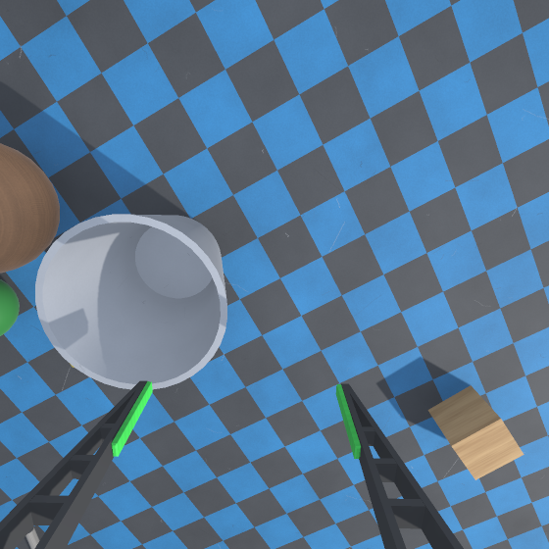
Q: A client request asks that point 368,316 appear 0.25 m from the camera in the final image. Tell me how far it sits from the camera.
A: roughly 0.241 m
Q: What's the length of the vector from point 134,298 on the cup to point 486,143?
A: roughly 0.223 m
